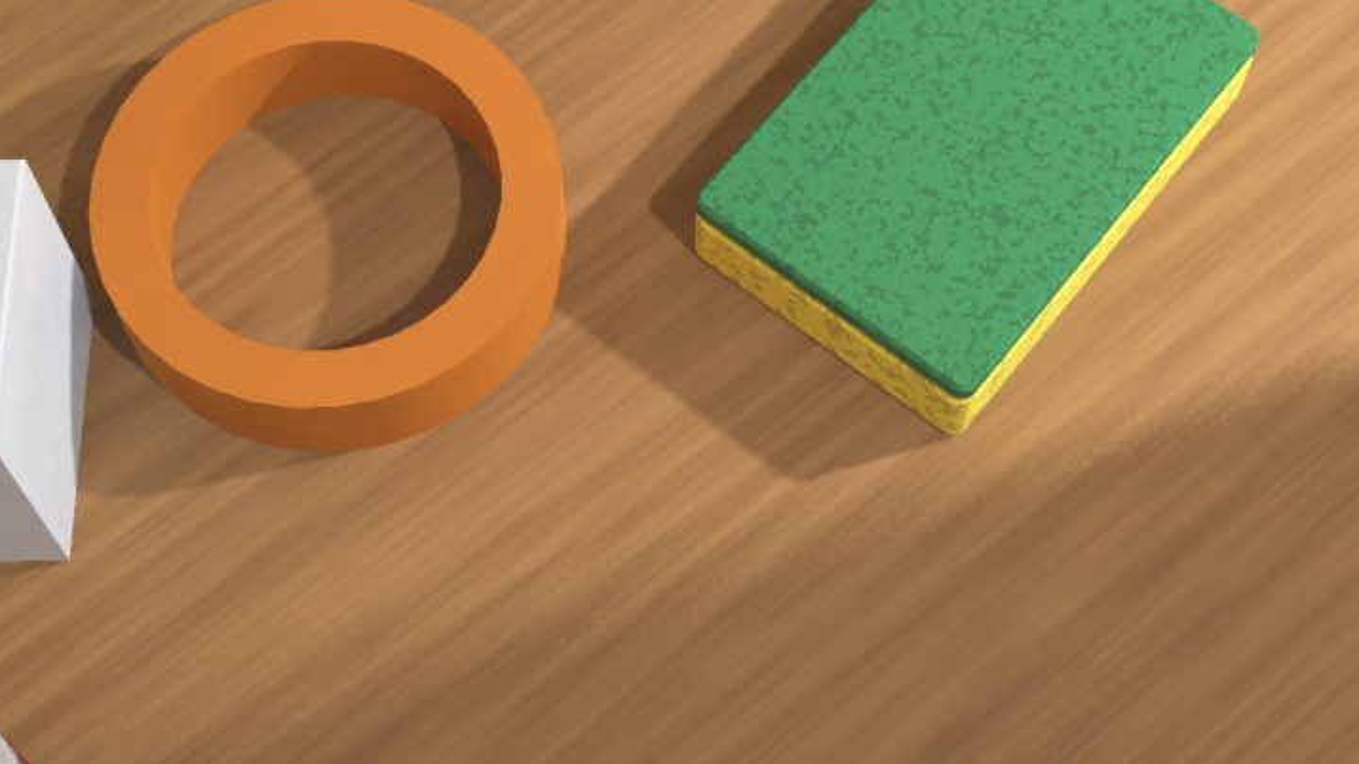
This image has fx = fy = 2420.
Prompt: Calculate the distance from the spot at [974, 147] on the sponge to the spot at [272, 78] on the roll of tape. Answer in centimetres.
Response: Approx. 15.8 cm.

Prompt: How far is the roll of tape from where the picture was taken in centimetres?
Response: Approx. 54.6 cm.

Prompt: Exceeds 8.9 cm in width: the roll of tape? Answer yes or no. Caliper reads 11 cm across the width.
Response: Yes.

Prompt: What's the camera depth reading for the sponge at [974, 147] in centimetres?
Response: Approx. 57.1 cm.

